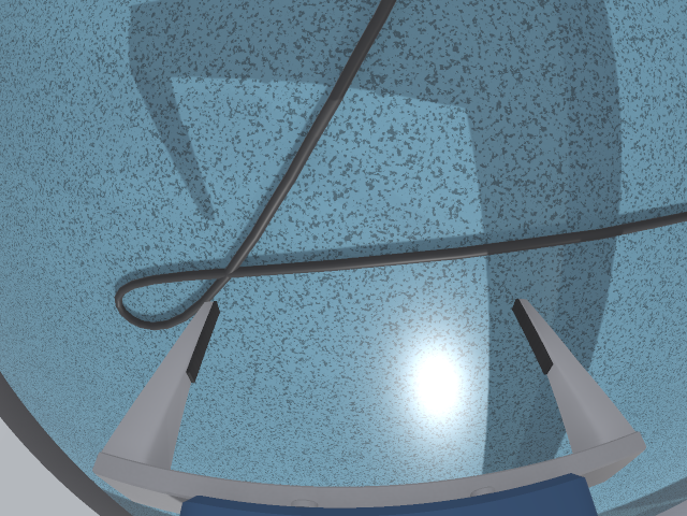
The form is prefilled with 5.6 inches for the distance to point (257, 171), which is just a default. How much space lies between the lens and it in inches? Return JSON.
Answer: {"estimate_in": 4.6}
